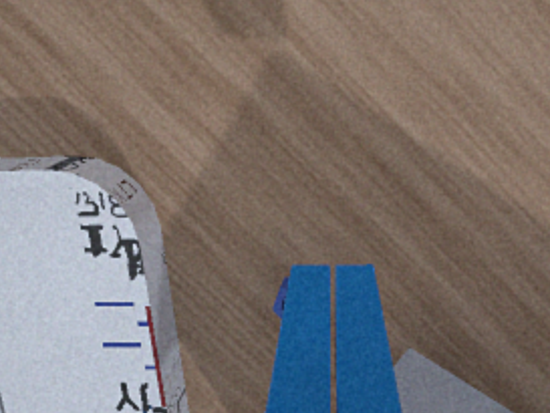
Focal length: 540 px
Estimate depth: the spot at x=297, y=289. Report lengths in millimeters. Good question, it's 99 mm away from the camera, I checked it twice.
99 mm.
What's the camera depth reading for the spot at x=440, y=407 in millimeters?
Approximately 145 mm.
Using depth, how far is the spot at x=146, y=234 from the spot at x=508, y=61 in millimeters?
Approximately 107 mm.
